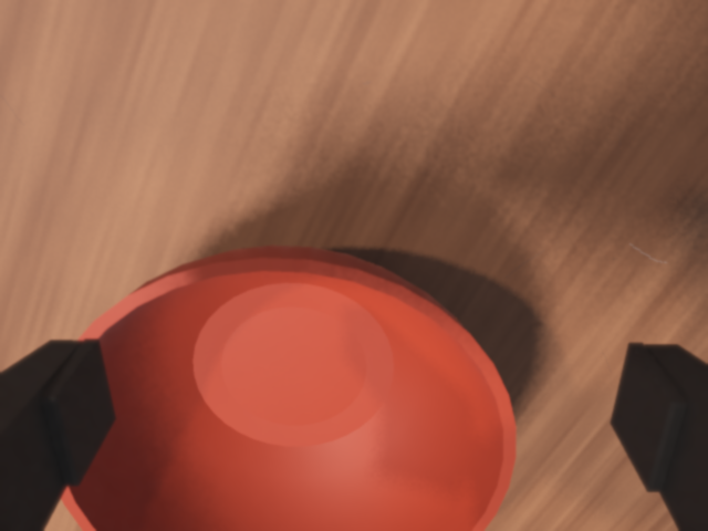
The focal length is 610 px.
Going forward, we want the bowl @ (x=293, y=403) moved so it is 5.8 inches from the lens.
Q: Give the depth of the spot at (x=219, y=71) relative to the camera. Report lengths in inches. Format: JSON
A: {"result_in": 5.8}
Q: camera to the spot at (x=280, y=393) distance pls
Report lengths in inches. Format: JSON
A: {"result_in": 7.3}
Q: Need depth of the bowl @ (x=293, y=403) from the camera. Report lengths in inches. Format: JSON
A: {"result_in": 7.4}
